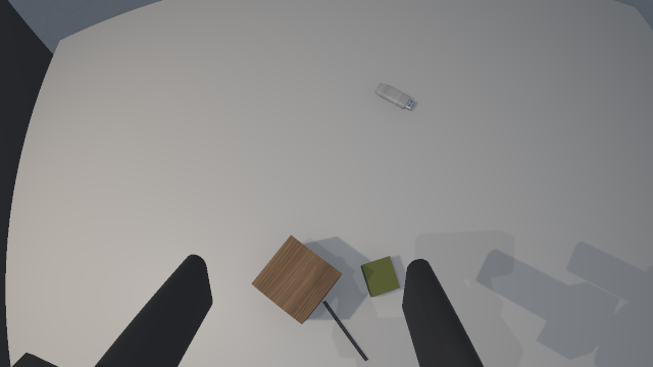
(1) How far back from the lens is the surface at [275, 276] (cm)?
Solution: 25.3cm from the camera.
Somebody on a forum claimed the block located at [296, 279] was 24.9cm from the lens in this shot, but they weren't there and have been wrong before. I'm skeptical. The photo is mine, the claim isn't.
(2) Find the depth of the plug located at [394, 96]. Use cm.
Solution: It's roughly 36.6cm from the lens.
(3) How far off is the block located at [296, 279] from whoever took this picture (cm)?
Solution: The depth is 25.2cm.
